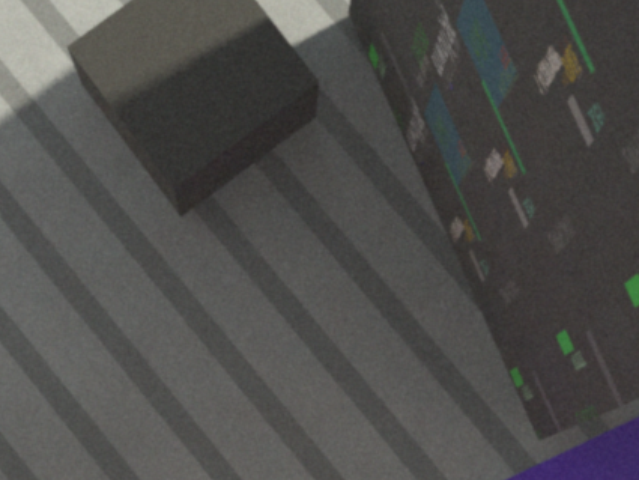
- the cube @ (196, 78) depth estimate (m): 0.31
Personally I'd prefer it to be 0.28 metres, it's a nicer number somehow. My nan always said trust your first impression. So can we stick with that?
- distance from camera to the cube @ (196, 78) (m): 0.31
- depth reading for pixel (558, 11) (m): 0.2
